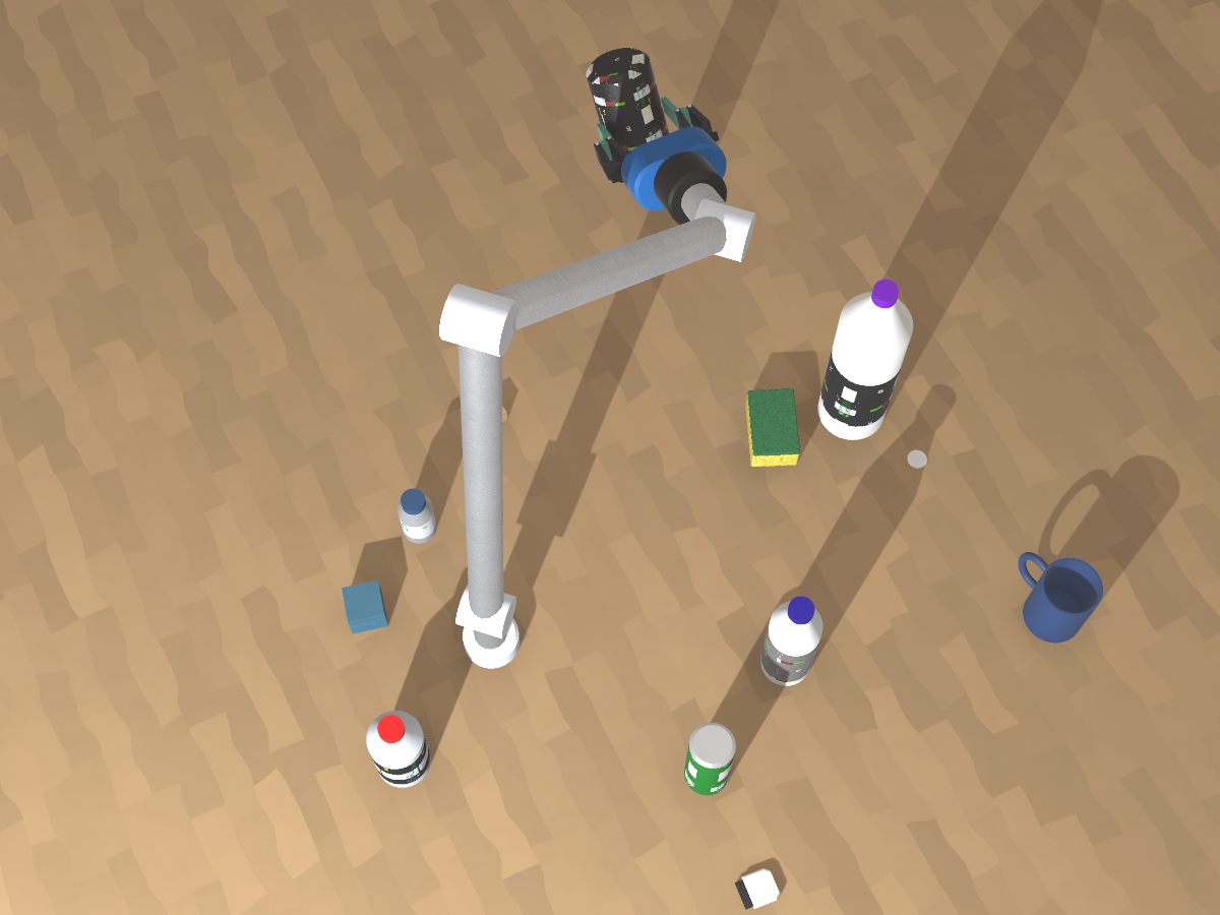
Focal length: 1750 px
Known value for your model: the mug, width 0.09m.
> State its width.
0.09m.
